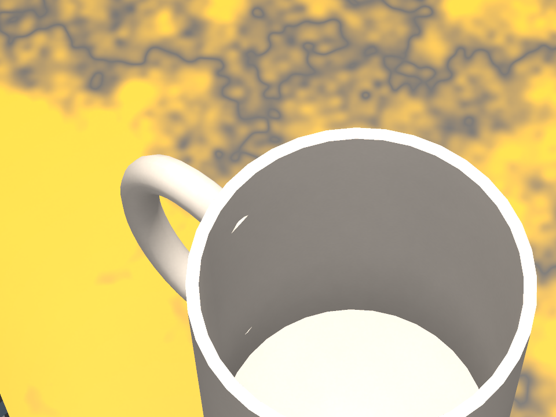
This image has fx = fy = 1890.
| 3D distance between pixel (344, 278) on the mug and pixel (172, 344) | 5.5 cm |
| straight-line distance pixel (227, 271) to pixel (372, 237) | 4.5 cm |
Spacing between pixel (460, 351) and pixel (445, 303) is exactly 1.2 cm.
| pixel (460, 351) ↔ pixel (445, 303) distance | 1.2 cm |
